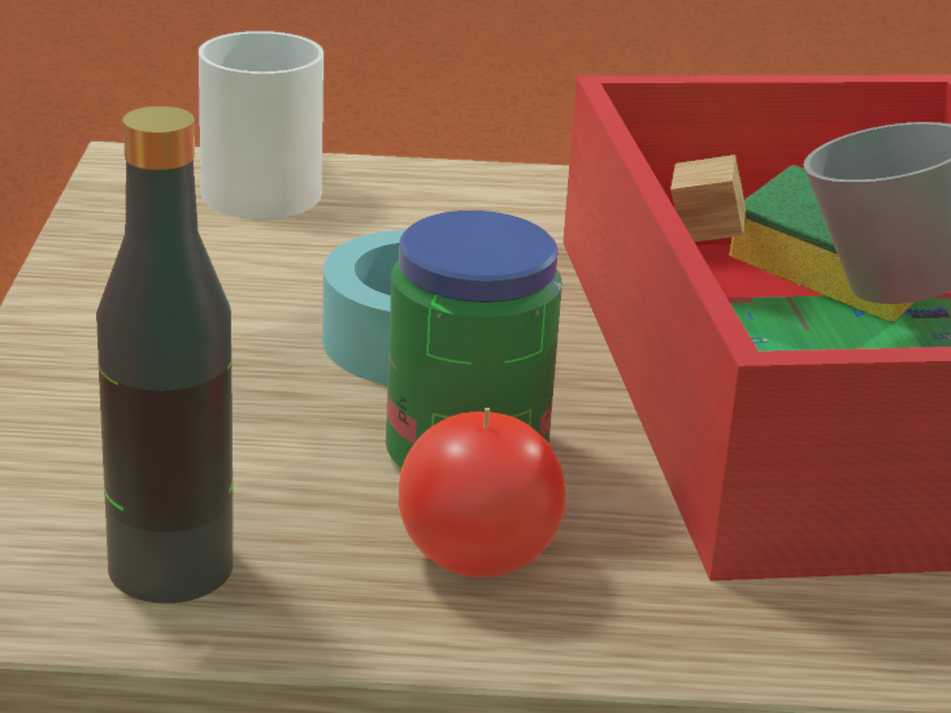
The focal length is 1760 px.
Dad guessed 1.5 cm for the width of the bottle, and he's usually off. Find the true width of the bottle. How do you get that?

Distance from the camera ≈ 78.2 cm
Edge pixels: (97, 356), (230, 353)
Span in the image = sqrt((230 - 97)^2 + (356 - 353)^2) = 133 px
Actual span = distance from the camera * span in the image / focal length = 78.2 * 133 / 1760 = 5.9 cm
